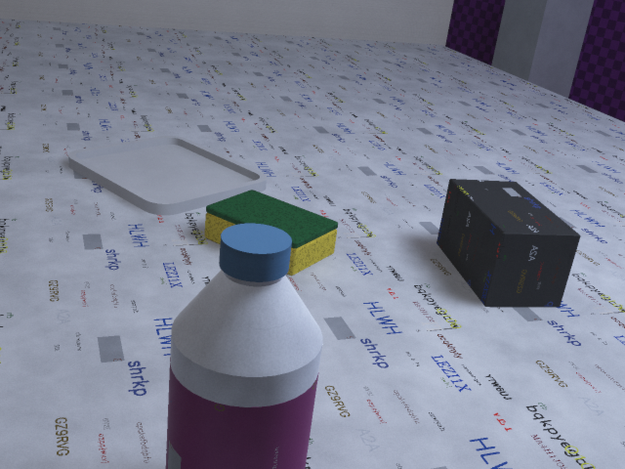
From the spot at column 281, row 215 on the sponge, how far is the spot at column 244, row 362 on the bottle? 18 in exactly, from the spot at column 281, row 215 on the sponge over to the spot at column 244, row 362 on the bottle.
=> 18 in
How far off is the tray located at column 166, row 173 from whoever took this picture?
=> Approx. 40 in
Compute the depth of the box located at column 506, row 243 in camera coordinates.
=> Approx. 29 in
